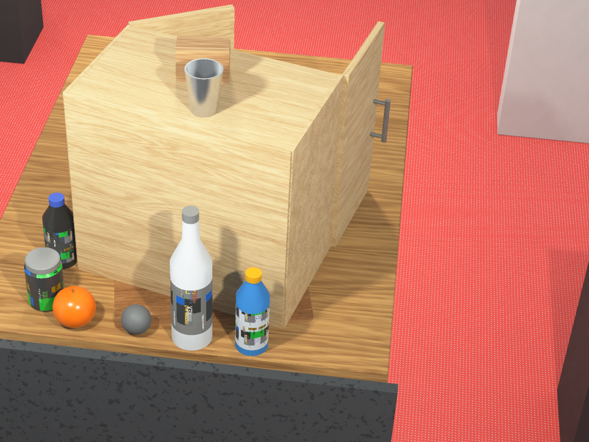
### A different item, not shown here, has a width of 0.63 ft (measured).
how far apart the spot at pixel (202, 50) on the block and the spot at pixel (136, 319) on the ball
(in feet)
About 1.7 ft.

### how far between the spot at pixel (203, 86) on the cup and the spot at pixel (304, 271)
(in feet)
About 1.5 ft.

